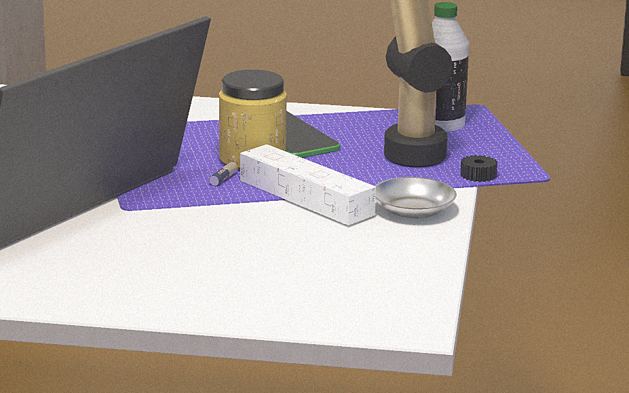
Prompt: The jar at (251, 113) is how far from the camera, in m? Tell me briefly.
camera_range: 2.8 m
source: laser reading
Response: It's 2.8 m.

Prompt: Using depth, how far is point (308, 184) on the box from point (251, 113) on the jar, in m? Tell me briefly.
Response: I get 0.2 m.

